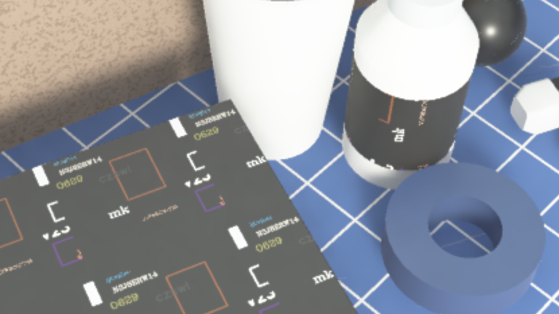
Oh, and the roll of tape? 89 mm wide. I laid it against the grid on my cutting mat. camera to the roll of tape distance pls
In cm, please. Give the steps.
True size = 8.9 cm (as stated)
Edge pixels: (385, 215), (537, 265)
Size in pixels = sqrt((537 - 385)^2 + (265 - 215)^2) = 160 px
Focal length: about 1150 px
Depth = focal length * true size / size in pixels = 1150 * 8.9 / 160 = 64.0 cm
